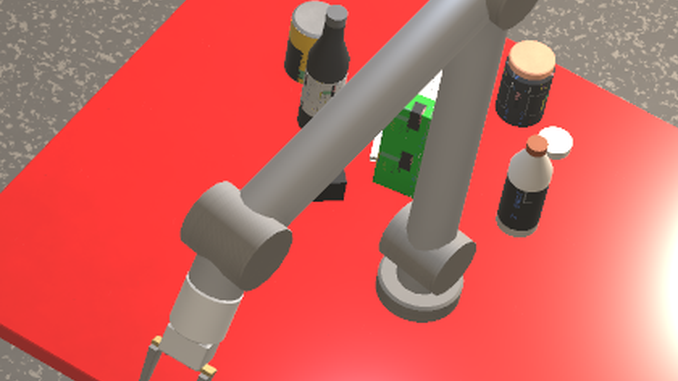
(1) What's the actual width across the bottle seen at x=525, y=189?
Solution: 6 cm
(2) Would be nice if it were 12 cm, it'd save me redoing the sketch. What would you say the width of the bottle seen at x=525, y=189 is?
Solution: 6 cm
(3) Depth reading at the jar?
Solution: 416 cm
